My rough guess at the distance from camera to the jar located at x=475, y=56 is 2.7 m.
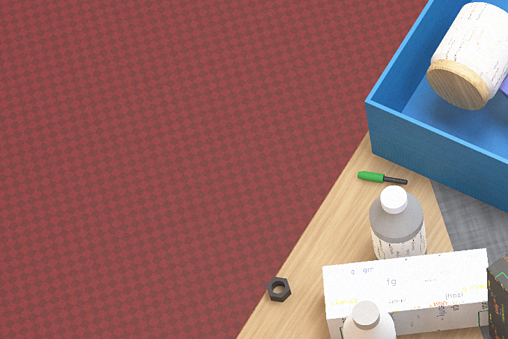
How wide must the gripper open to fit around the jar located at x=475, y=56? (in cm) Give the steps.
Distance from the camera ≈ 203.1 cm
Edge pixels: (444, 37), (506, 74)
Span in the image = √((506 - 444)² + (74 - 37)²) = 72 px
Focal length ≈ 1710 px
Actual span = distance from the camera × span in the image / focal length = 203.1 × 72 / 1710 = 8.6 cm
